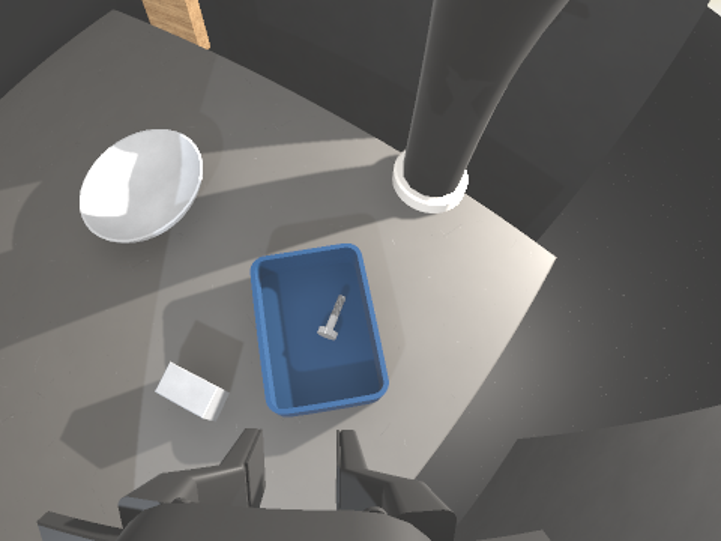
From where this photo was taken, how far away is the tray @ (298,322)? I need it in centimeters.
43.5

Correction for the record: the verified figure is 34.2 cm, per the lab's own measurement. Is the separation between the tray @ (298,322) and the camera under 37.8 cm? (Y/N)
Y.

